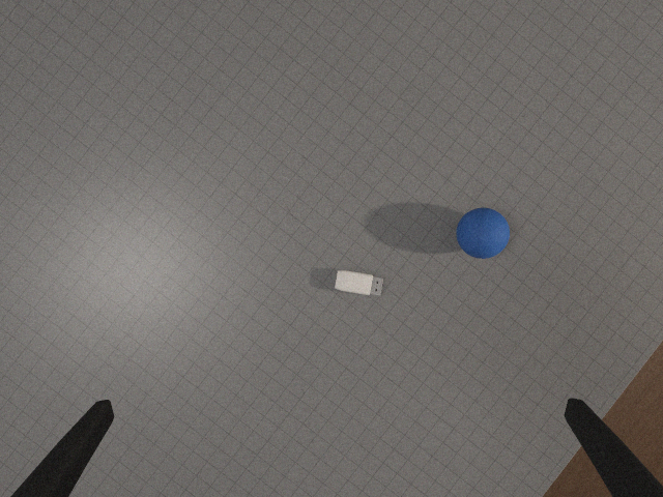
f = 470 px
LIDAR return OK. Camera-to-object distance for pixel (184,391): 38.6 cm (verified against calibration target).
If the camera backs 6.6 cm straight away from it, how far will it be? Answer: 45.2 cm
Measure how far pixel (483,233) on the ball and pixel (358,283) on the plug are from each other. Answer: Roughly 10.2 cm
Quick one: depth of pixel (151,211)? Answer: Roughly 38.4 cm
